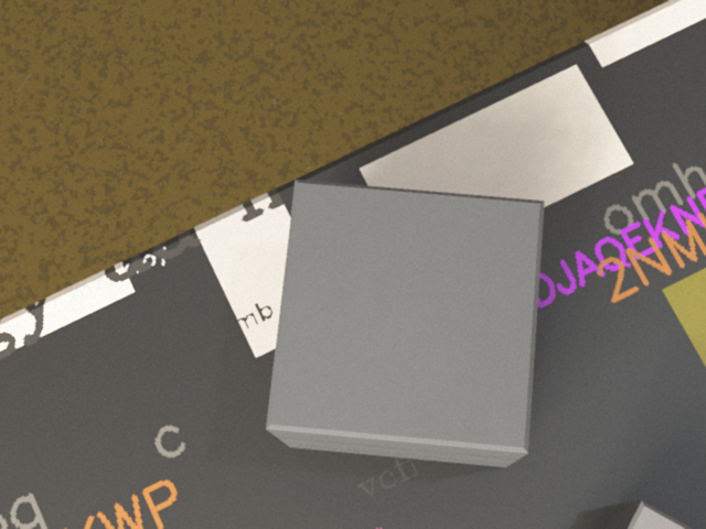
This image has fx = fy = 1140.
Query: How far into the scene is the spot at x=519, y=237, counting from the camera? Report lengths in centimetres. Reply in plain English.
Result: The range from the camera to the spot at x=519, y=237 is 22.3 centimetres.
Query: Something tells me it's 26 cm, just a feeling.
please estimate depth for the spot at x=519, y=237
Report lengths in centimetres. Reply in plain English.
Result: The spot at x=519, y=237 is at a depth of 22.3 centimetres.
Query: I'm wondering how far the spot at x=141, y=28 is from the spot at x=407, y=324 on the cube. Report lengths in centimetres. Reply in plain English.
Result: Measured in 3D, the distance from the spot at x=407, y=324 on the cube to the spot at x=141, y=28 is 90 centimetres.
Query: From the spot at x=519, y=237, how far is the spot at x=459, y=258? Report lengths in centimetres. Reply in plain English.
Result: A string stretched from the spot at x=519, y=237 to the spot at x=459, y=258 would measure 1.2 centimetres.
